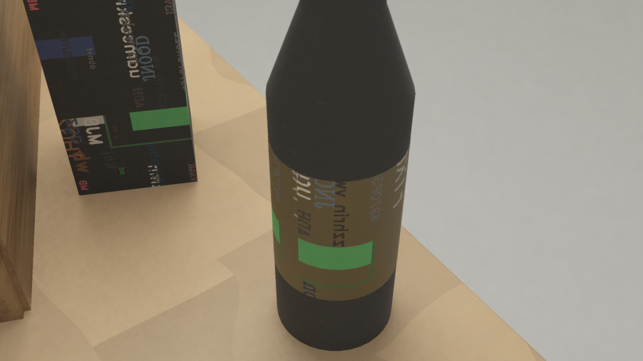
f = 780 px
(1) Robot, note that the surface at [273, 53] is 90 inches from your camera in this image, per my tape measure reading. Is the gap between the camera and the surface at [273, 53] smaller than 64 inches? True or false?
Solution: False
